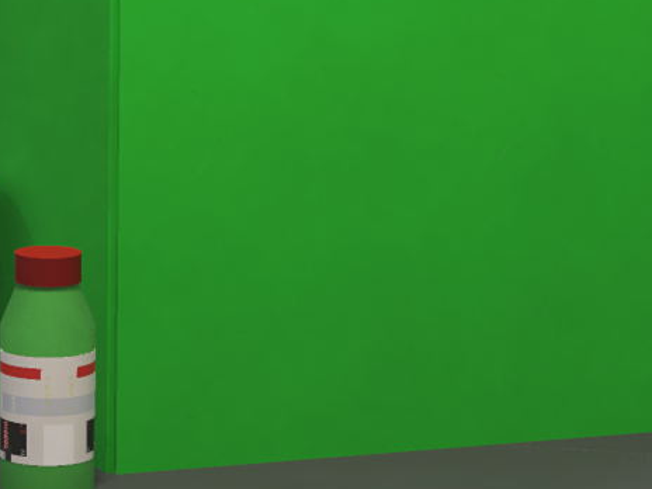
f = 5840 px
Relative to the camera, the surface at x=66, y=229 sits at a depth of 8.8 feet.
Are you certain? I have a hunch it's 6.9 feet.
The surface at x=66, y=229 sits 8.8 feet from the camera.
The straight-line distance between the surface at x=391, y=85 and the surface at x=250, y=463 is 0.6 feet.
